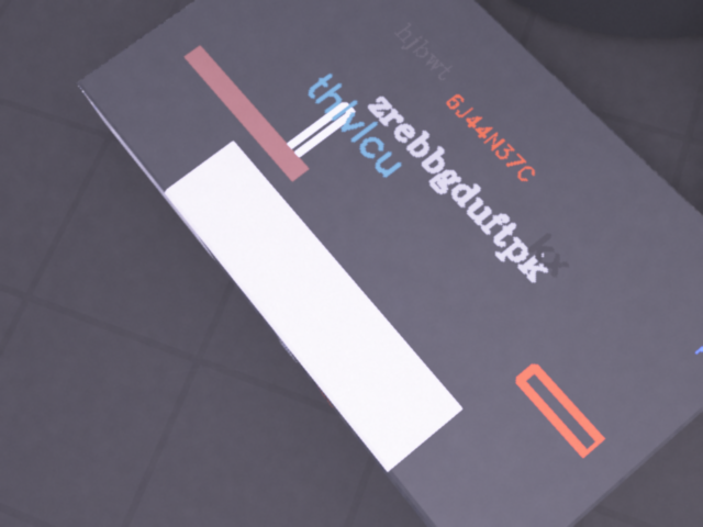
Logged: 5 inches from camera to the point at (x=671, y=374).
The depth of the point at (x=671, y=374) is 5 inches.
